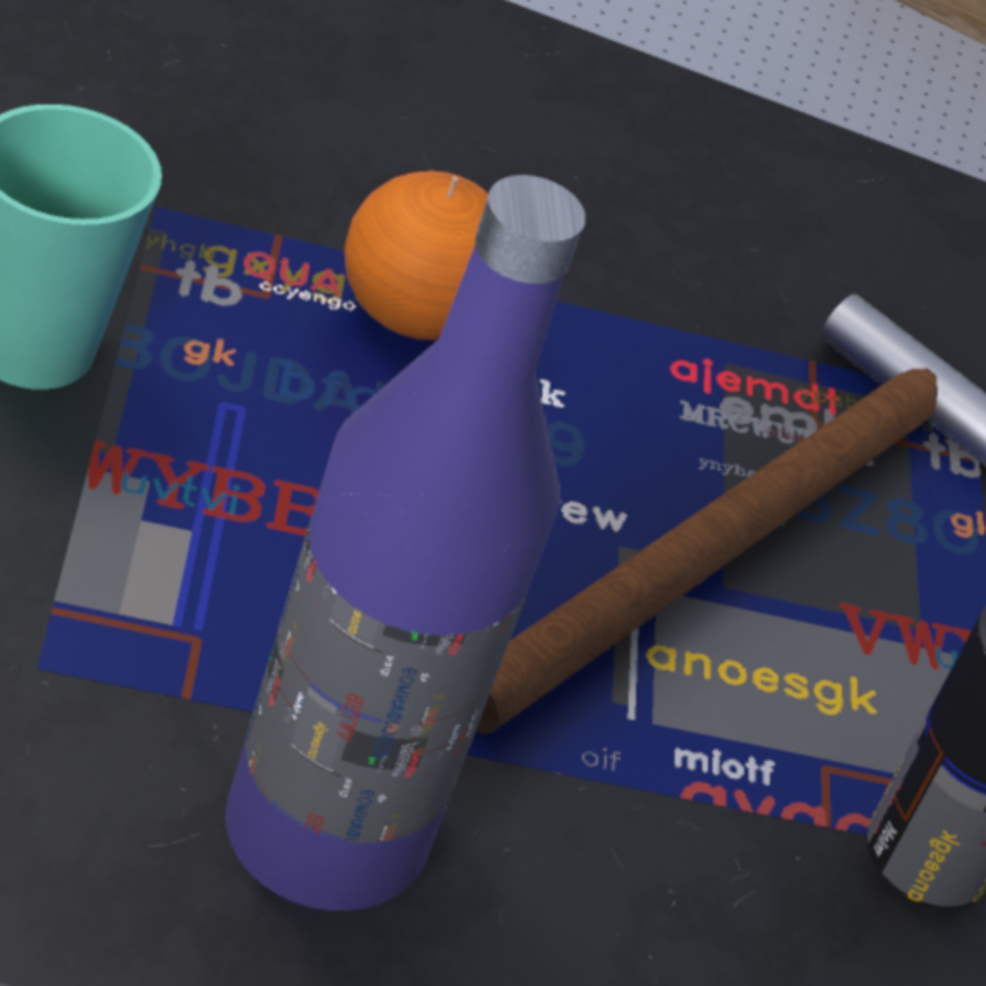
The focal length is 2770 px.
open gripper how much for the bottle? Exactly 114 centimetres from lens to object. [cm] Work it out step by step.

Depth ~ 114.0 cm (given)
Opposite edges: (317, 502), (529, 581)
Size in the image = sqrt((529 - 317)**2 + (581 - 502)**2) = 226 px
Real size = depth * size in the image / focal length = 114.0 * 226 / 2770 = 9.3 cm
